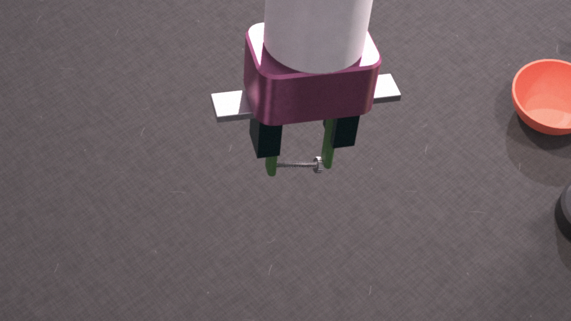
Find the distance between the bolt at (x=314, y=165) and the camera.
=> around 59 centimetres
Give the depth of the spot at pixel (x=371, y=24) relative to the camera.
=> around 114 centimetres
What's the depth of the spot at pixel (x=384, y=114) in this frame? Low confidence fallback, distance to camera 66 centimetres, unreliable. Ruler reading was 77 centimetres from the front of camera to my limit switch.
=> around 105 centimetres
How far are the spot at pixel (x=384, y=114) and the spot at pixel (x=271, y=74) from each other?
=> around 58 centimetres
